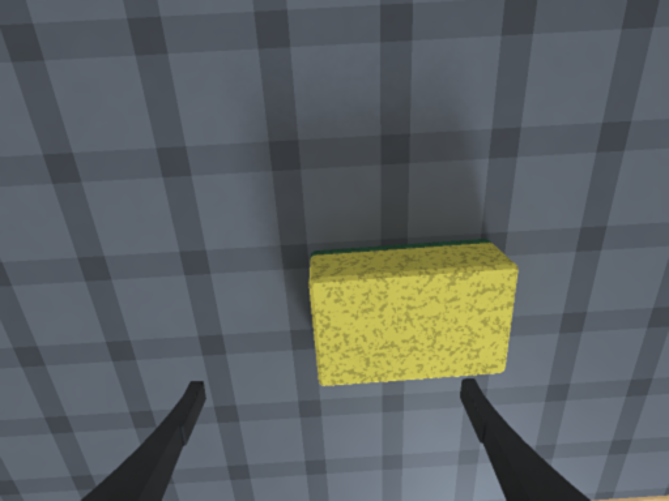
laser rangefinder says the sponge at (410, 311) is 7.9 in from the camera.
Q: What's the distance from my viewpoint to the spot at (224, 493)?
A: roughly 12 in
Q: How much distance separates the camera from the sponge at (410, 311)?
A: 7.9 in
